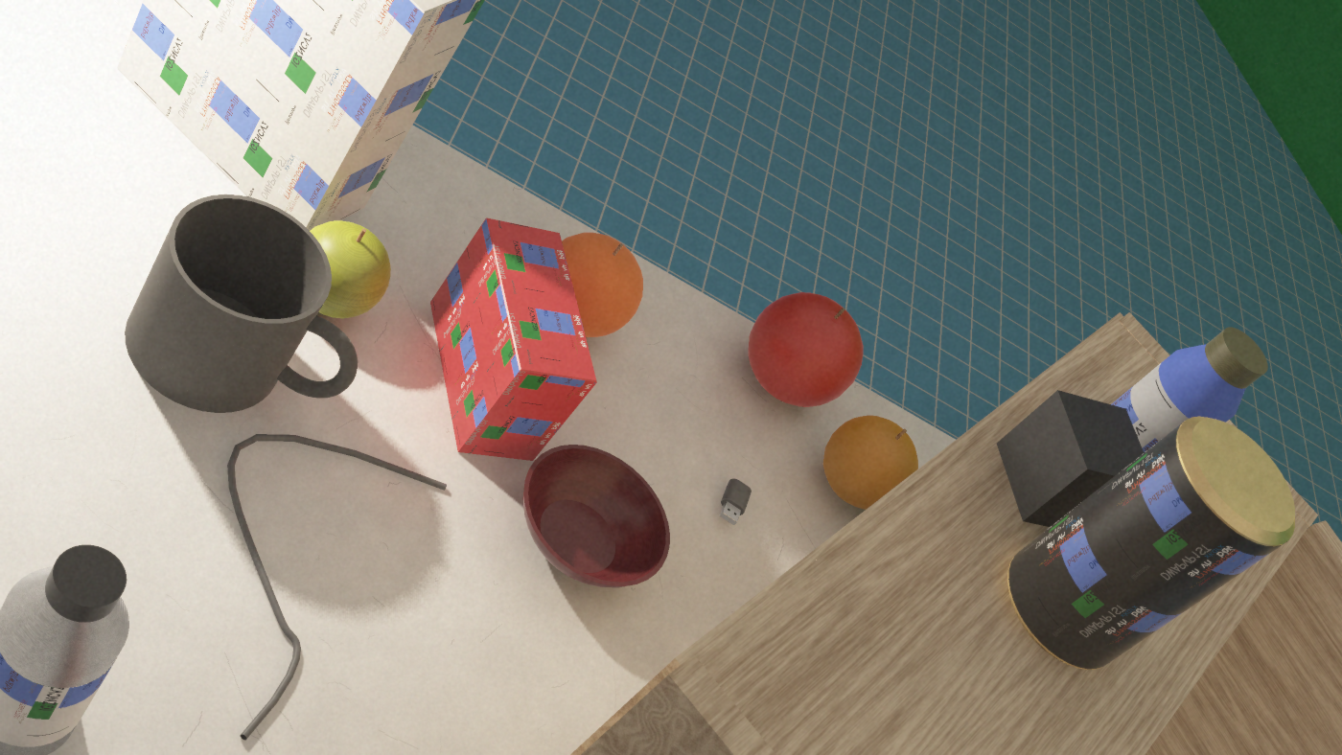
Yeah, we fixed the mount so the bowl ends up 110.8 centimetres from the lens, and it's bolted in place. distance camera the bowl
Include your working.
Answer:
Depth: about 110.8 cm (your figure)
There's nothing to calculate: the depth is 110.8 cm.
